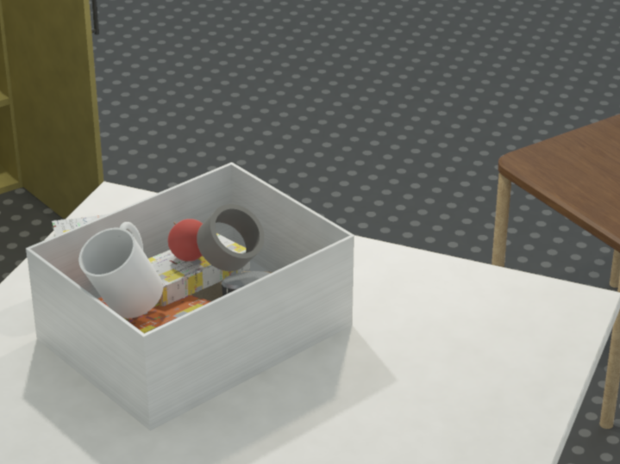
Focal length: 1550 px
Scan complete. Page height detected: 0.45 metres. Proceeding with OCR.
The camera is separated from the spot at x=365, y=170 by 4.16 metres.
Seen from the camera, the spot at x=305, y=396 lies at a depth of 2.32 metres.
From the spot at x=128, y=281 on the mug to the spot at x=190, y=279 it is 0.15 metres.
